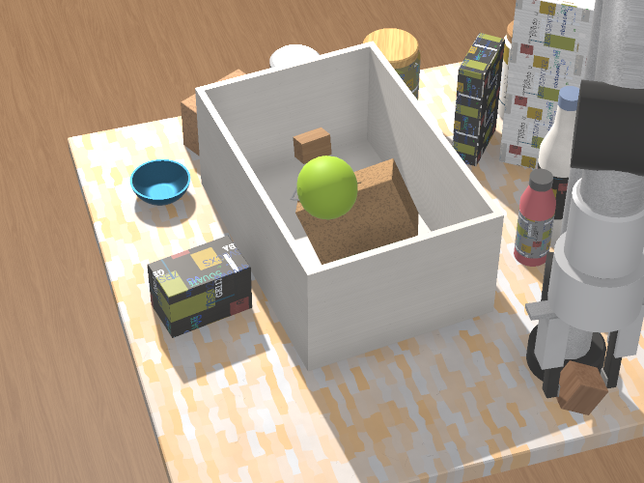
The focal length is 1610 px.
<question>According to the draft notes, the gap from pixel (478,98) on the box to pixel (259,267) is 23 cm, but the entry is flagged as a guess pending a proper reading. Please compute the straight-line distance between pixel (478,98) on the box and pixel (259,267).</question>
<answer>around 39 cm</answer>
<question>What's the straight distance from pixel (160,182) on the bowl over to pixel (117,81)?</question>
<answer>around 123 cm</answer>
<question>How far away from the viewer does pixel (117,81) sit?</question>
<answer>around 343 cm</answer>
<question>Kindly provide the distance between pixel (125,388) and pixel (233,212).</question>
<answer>around 78 cm</answer>
